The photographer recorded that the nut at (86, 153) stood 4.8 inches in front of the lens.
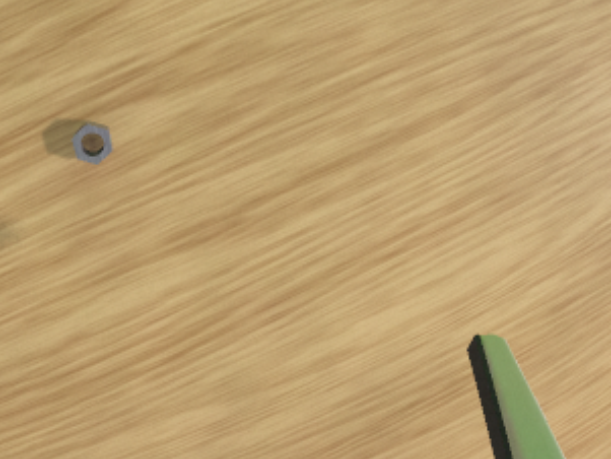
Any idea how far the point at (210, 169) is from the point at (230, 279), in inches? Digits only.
1.1
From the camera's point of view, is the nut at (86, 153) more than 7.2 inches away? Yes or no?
No.
